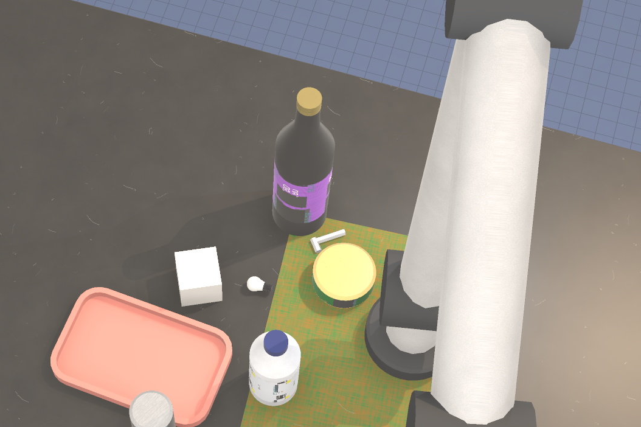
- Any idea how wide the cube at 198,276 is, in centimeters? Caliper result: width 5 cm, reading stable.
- 5 cm.
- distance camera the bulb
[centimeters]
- 163 cm.
